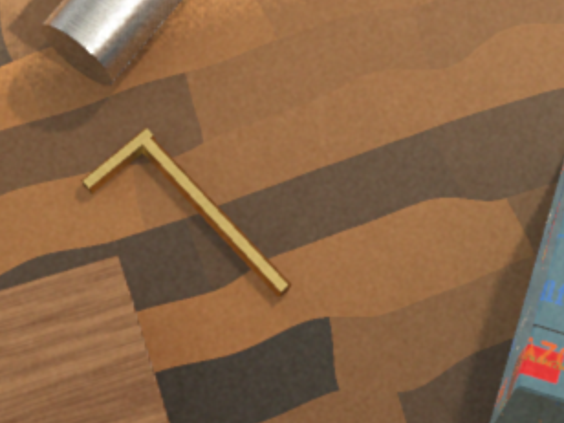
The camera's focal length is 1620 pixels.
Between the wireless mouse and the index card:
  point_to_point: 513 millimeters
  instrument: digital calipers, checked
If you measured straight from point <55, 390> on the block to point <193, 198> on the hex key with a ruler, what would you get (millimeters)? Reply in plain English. They're about 88 millimeters apart.
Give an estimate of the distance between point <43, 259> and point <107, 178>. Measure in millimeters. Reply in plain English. It comes to 31 millimeters.
